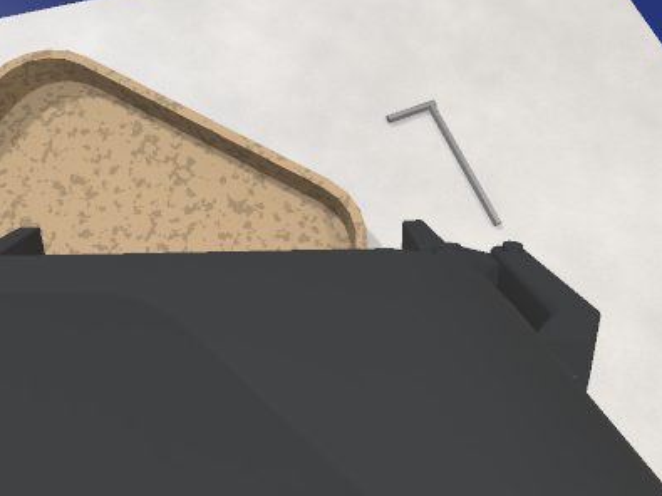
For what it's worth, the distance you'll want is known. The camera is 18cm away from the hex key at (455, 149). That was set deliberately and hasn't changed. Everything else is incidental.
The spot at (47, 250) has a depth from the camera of 15.6cm.
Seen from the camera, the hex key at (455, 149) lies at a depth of 18cm.
